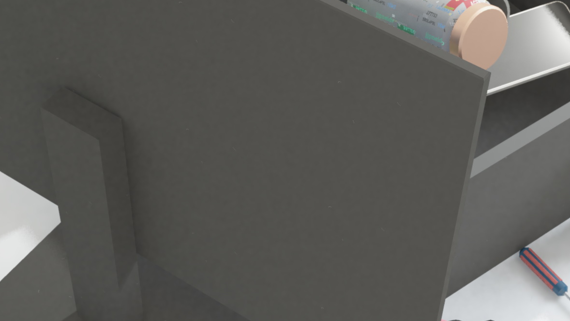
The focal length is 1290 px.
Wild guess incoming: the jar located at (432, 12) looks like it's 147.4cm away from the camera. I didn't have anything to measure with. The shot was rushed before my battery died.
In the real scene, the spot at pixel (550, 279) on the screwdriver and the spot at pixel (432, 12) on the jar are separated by 26.4cm, point to point.
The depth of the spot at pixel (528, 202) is 114.1cm.
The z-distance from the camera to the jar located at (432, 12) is 113.6cm.
